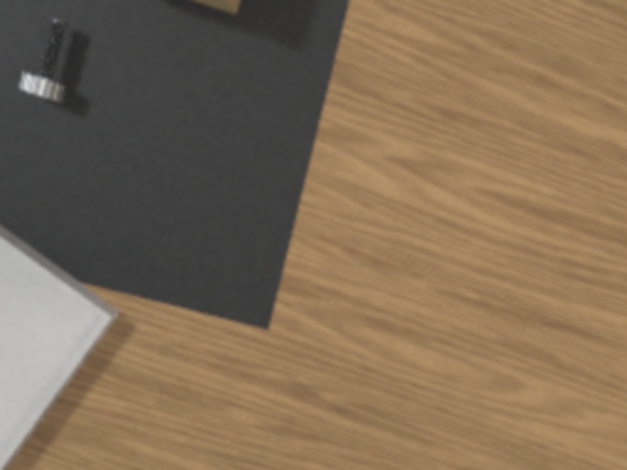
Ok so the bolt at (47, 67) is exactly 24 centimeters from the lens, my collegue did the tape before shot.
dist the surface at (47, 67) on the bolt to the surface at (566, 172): 18.9 centimeters
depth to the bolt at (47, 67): 24 centimeters
